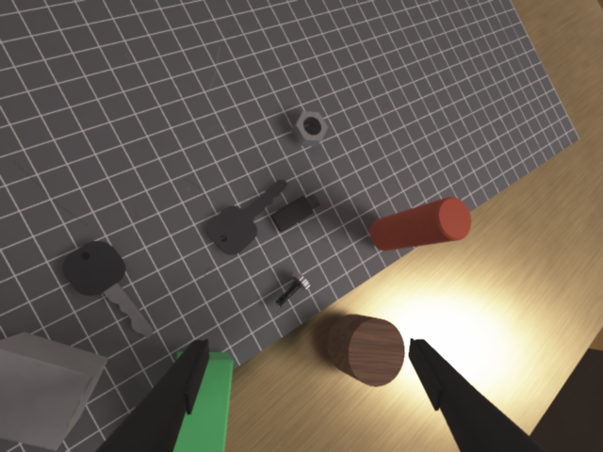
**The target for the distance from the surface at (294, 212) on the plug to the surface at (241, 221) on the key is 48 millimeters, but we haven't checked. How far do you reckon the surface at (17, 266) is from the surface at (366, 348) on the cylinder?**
About 181 millimeters.

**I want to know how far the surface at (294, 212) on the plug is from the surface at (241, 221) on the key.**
About 33 millimeters.

